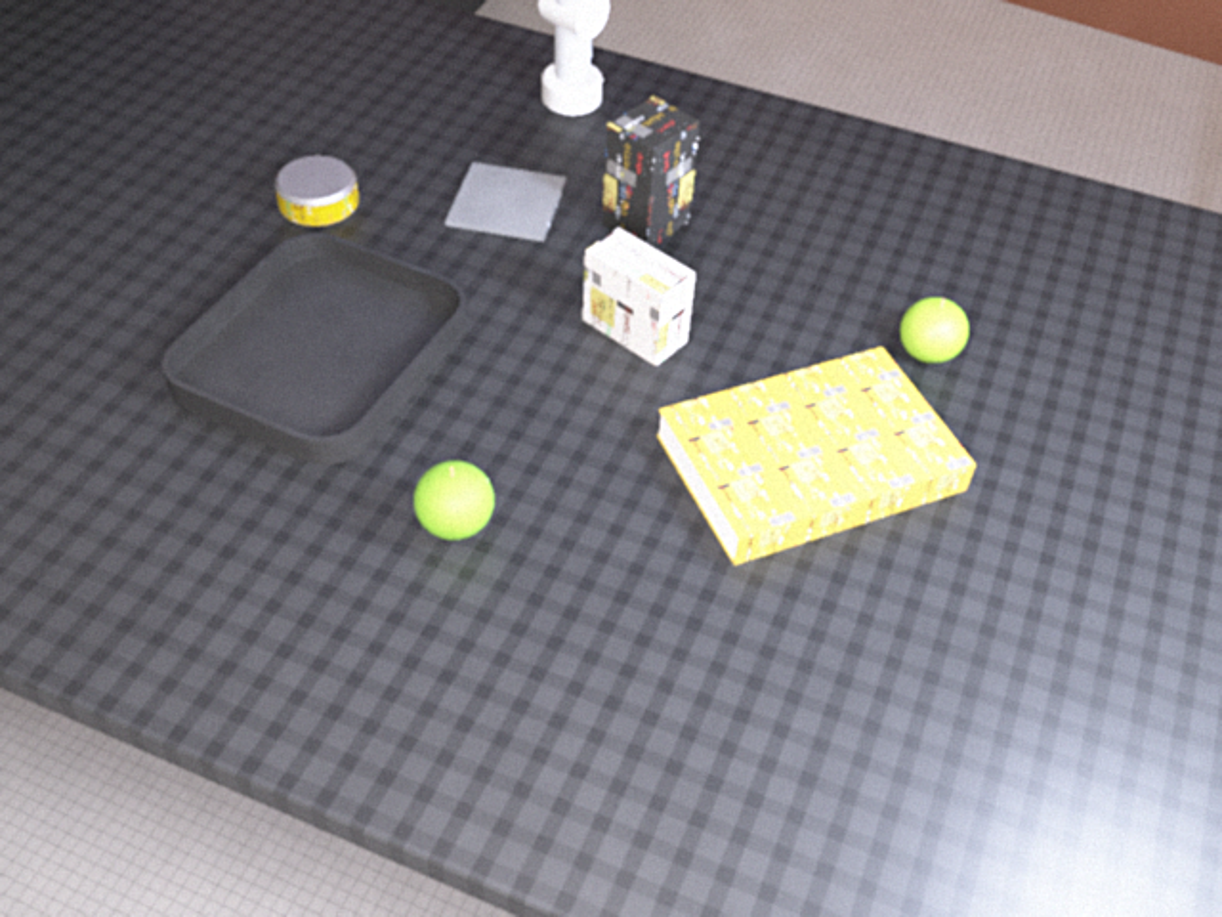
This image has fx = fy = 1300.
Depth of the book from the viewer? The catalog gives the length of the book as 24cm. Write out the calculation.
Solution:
Real size = 24.0 cm (your figure)
Edge pixels: (690, 489), (932, 411)
Size in pixels = √((932 − 690)² + (489 − 411)²) = 254 px
Distance = focal length × real size / size in pixels = 1300 × 24.0 / 254 = 122.8 cm
